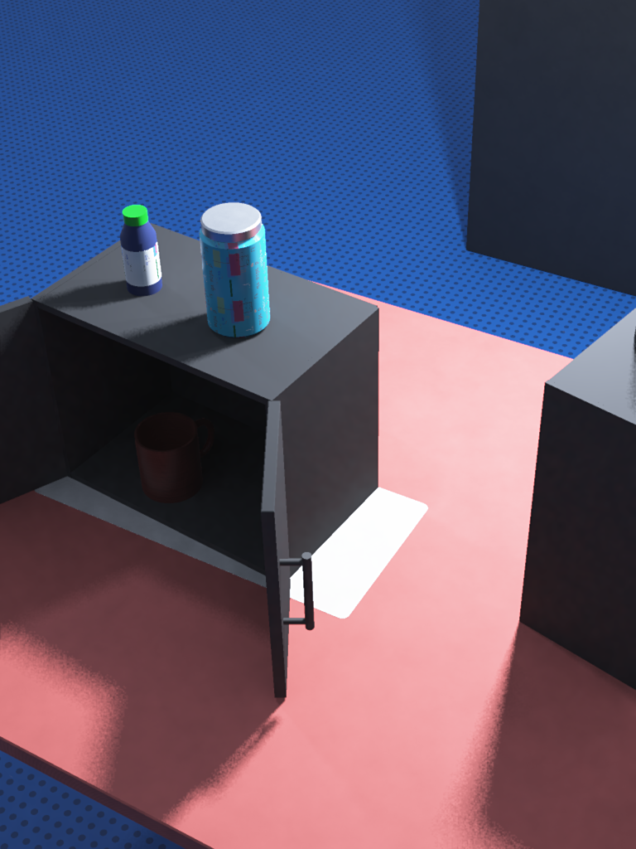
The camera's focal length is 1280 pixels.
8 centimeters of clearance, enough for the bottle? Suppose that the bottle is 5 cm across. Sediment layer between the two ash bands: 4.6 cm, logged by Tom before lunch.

Yes

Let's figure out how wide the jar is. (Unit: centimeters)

8

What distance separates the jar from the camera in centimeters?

164

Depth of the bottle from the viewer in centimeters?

176

